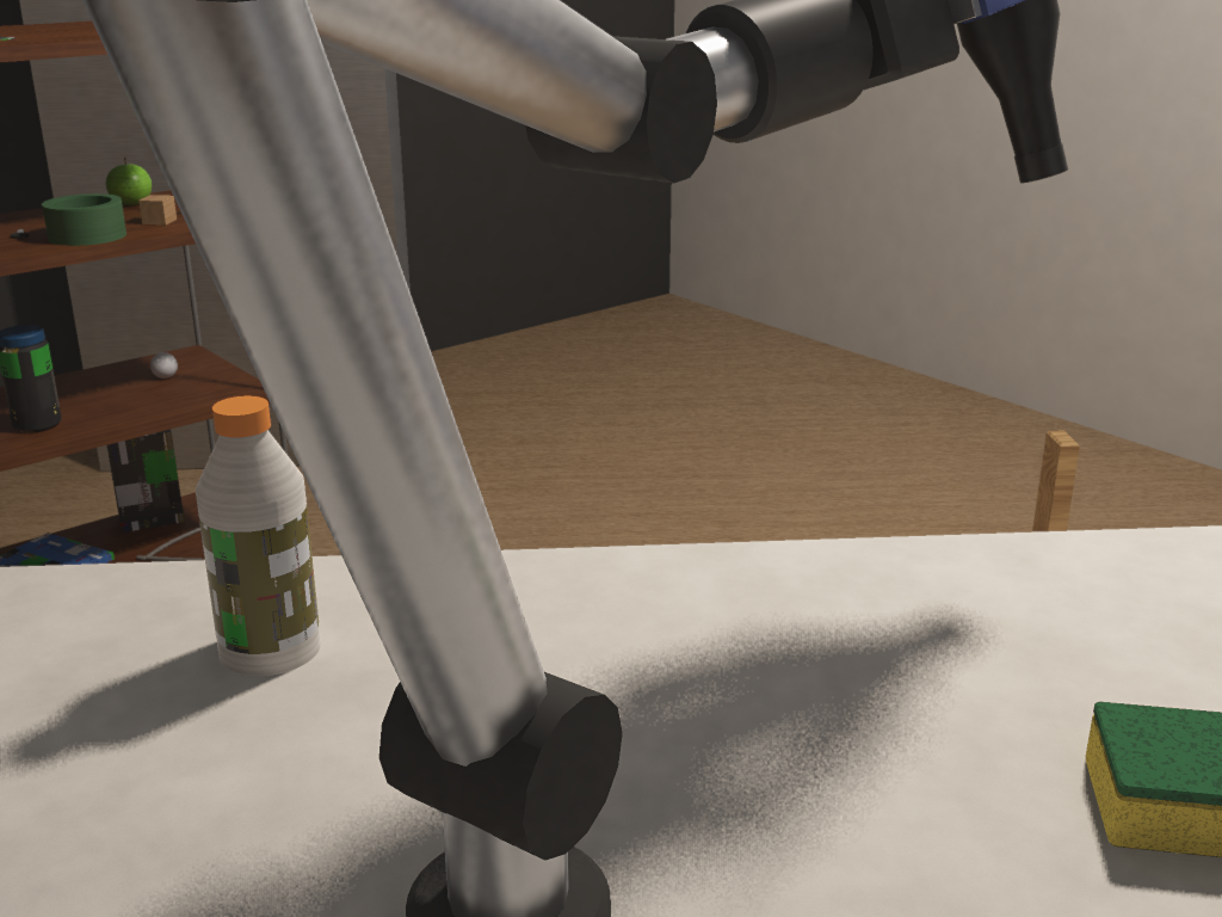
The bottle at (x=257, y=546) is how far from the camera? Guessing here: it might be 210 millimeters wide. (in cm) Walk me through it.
True size ≈ 5.8 cm
Endpoints: (203, 542), (308, 529)
Size in the image = sqrt((308 - 203)^2 + (542 - 529)^2) = 106 px
Focal length ≈ 1290 px
Distance from the camera = focal length * true size / size in the image = 1290 * 5.8 / 106 = 70.6 cm
